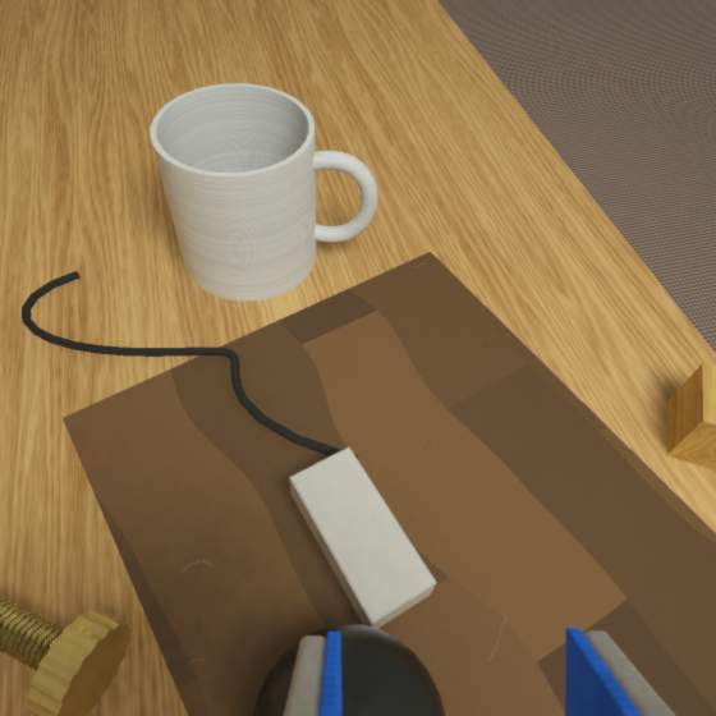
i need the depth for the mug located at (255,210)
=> Its depth is about 300 mm.
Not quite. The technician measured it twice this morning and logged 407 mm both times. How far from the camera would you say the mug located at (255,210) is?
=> You said it's 407 mm.
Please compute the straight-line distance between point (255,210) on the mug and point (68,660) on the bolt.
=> 287 mm
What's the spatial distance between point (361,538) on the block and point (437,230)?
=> It comes to 312 mm.
